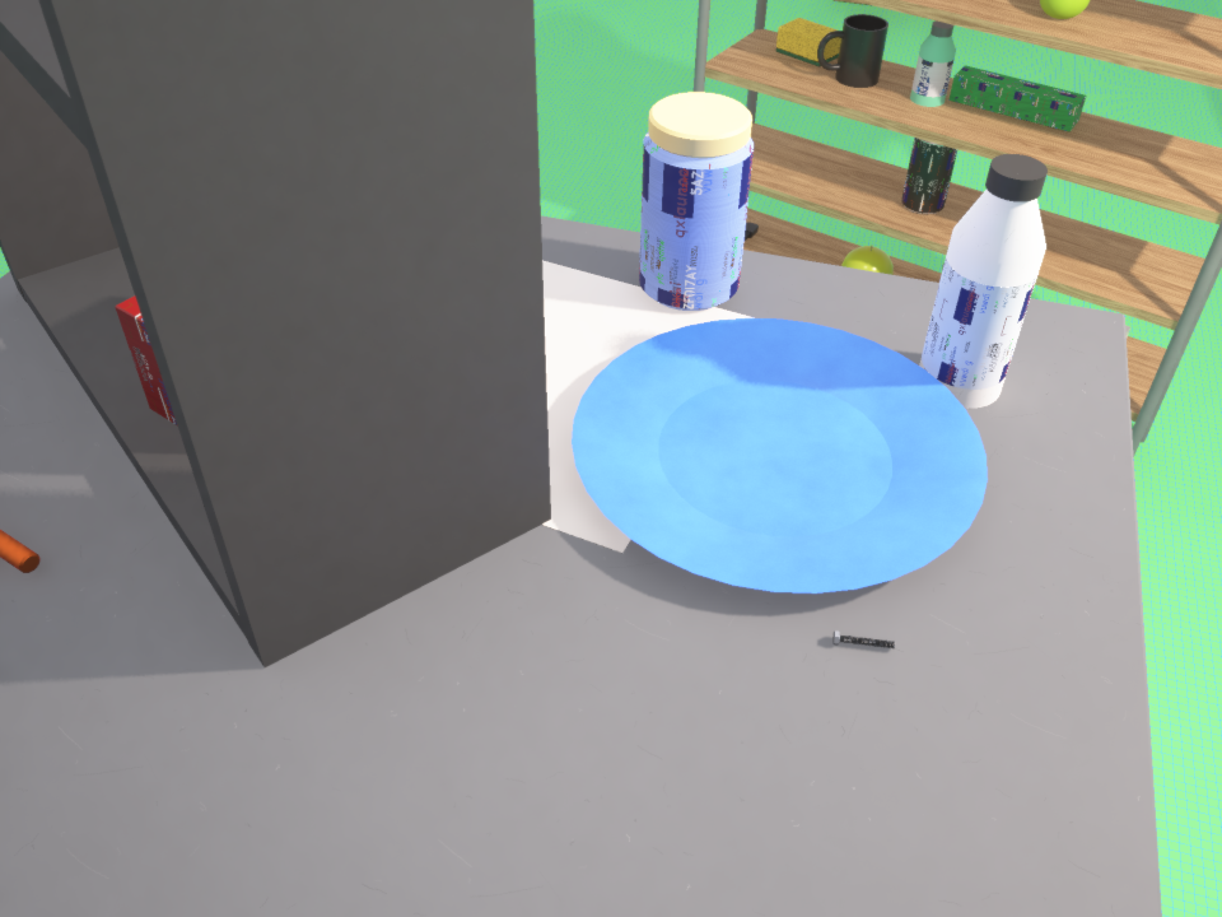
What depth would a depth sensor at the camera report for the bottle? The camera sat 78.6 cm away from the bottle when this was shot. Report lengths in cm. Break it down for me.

Depth = 78.6 cm (given)
Answer: 78.6 cm
